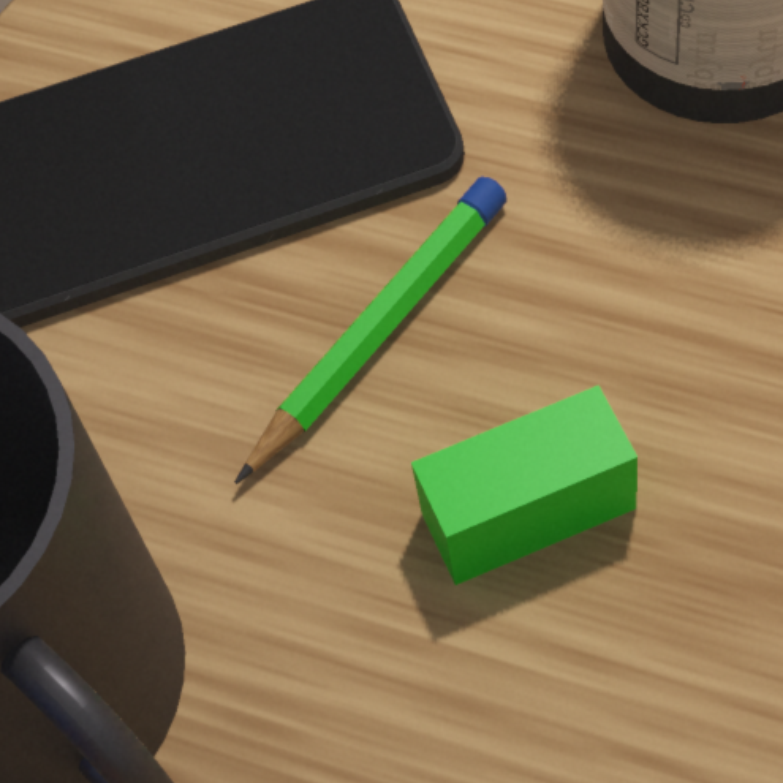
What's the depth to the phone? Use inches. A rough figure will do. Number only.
21
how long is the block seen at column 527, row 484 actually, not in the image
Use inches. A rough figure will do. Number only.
2
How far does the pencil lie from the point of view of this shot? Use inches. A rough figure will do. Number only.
19
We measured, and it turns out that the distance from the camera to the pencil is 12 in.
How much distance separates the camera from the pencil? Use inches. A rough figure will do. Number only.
12
